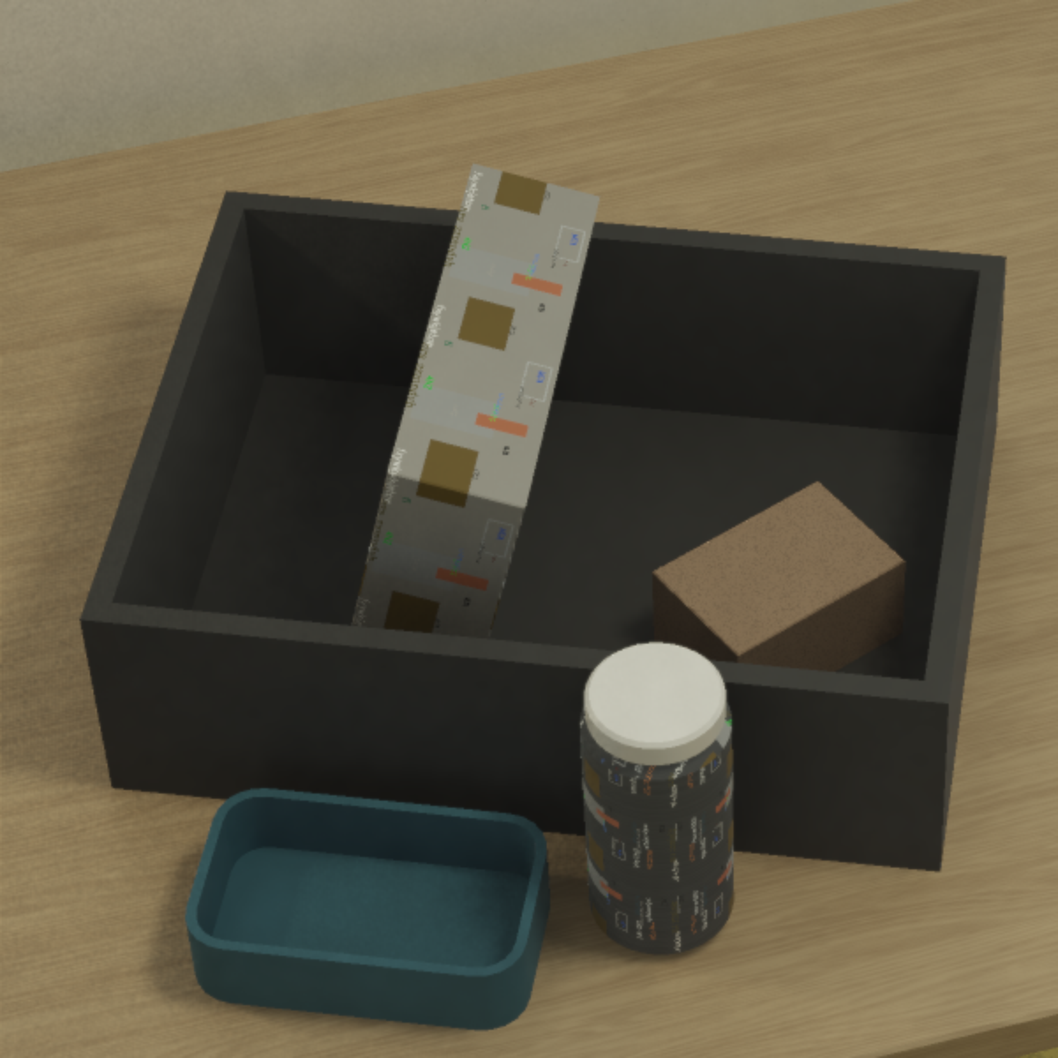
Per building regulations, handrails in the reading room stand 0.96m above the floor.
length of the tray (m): 0.16
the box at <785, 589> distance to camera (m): 1.88
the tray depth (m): 1.81
